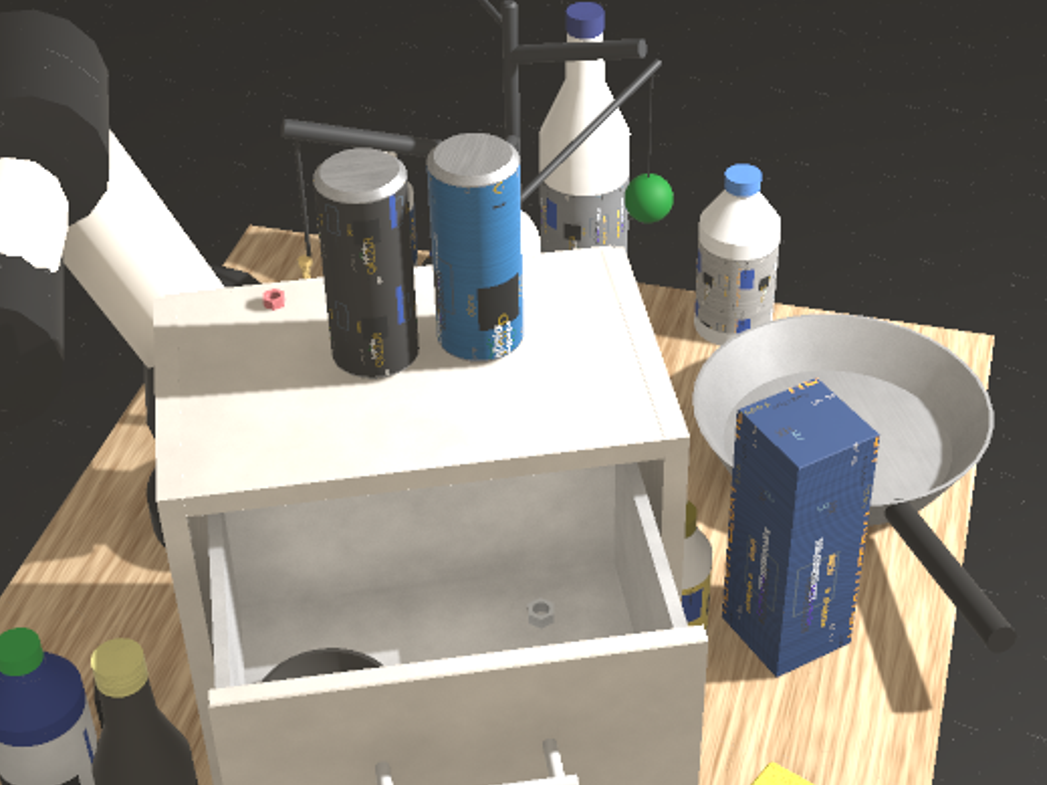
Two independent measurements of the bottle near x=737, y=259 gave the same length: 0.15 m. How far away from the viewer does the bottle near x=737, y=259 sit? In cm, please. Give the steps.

Physical span = 15.0 cm, as given
Edges: (733, 334), (743, 163)
Apparent span = √((743 − 733)² + (334 − 163)²) = 171 px
Focal length ≈ 1860 px
Distance from the camera = focal length × physical span ÷ apparent span = 1860 × 15.0 ÷ 171 = 163.2 cm
